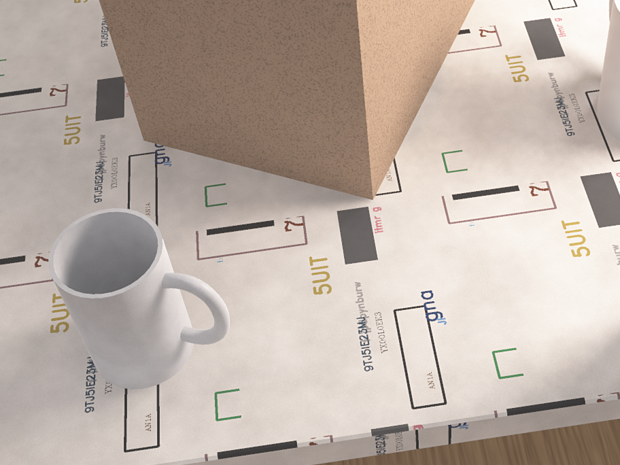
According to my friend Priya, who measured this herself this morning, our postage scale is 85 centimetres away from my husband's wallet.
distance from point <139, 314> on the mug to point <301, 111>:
20 centimetres
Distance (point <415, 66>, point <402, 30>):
6 centimetres
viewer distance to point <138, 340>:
66 centimetres
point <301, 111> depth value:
74 centimetres
